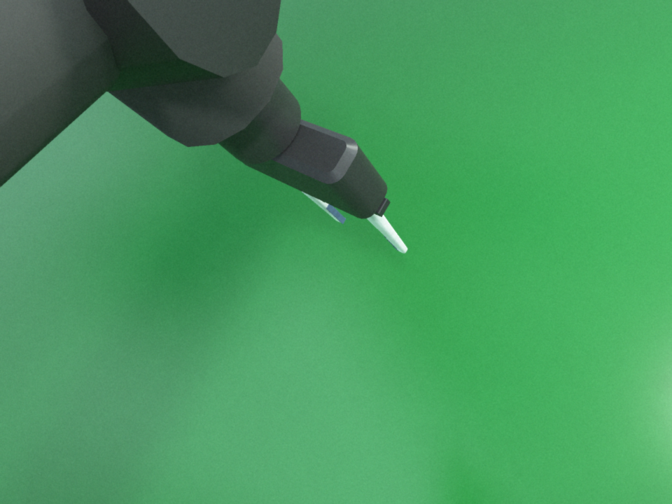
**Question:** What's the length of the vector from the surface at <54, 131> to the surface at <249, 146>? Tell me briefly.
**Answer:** About 0.109 m apart.

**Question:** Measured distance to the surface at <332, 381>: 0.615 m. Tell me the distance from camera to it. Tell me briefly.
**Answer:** Depth: 0.615 m.

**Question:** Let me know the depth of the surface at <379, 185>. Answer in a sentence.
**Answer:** The camera is 0.267 m from the surface at <379, 185>.

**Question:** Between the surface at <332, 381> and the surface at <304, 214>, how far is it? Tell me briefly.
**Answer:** 0.294 m

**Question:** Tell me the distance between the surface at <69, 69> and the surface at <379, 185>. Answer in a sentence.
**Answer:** It comes to 0.166 m.

